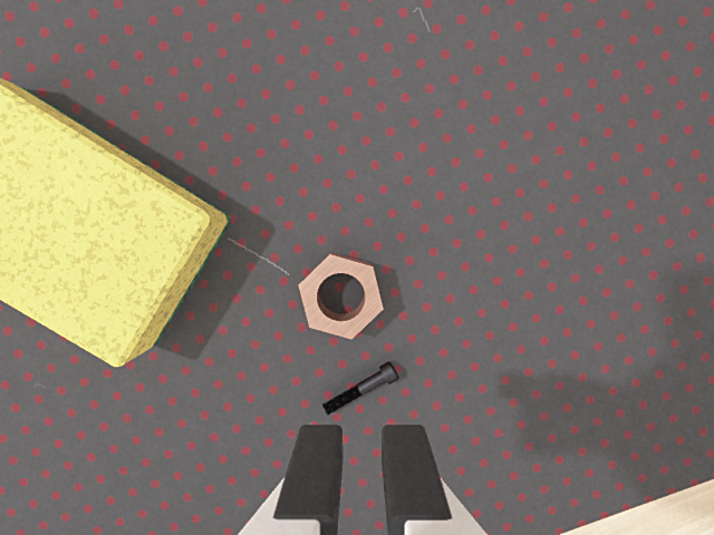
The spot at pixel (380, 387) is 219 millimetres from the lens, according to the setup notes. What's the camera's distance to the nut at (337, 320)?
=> 200 millimetres.
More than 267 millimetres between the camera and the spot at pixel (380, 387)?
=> No.
